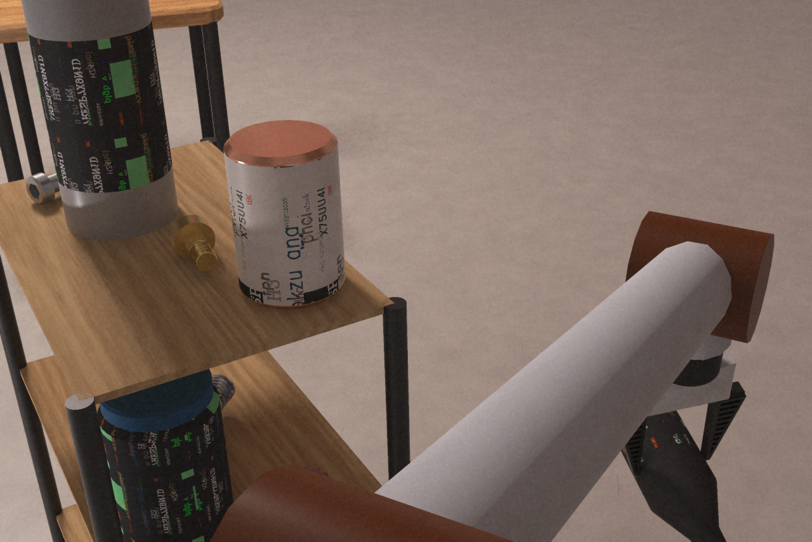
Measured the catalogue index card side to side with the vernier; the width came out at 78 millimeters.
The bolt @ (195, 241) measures 29 millimeters across.
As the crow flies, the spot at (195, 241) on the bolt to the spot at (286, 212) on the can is 111 millimeters.
